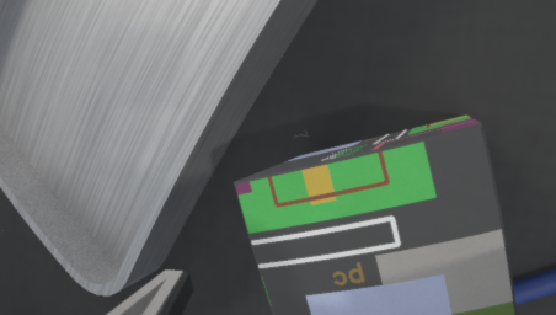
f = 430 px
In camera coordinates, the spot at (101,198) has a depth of 23 cm.
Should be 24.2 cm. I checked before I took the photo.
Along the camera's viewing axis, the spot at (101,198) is 24.2 cm out.
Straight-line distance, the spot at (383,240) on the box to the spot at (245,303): 12.5 cm.
